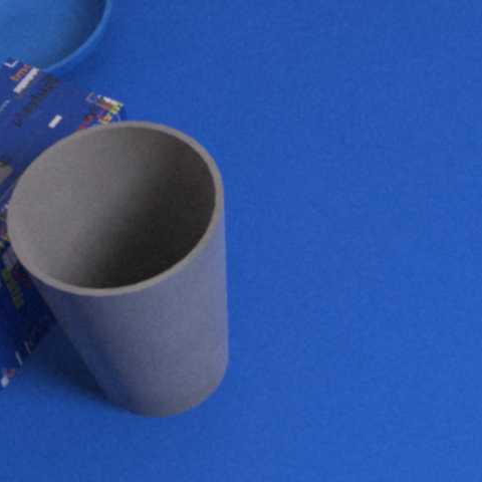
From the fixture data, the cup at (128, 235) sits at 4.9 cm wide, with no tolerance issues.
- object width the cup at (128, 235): 4.9 cm.
